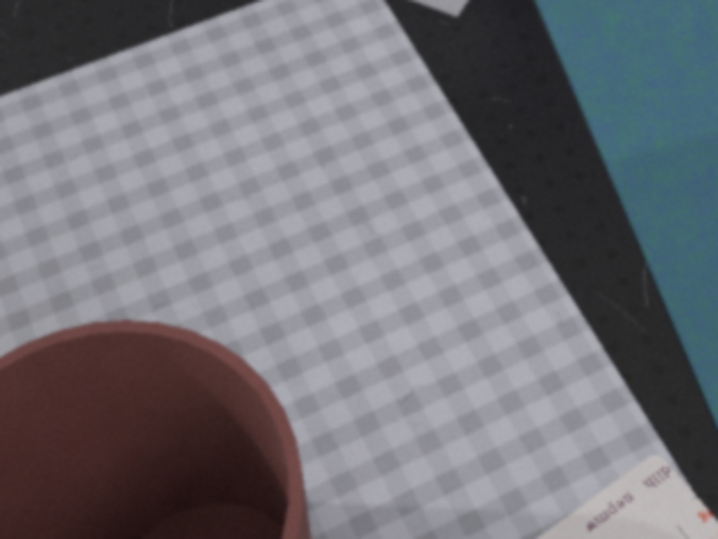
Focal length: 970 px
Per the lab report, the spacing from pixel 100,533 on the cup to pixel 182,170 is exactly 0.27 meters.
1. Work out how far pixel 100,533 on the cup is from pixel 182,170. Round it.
0.27 meters.
